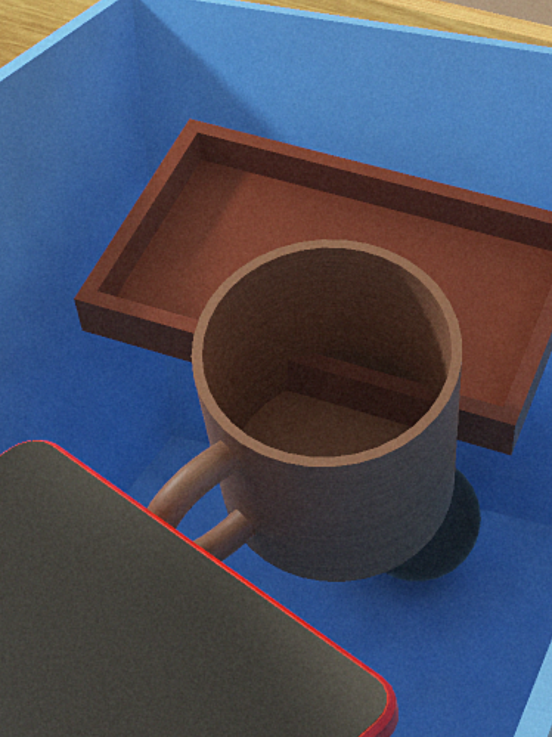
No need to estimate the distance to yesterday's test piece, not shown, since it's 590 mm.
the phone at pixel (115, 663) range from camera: 358 mm
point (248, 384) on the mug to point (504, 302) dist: 100 mm
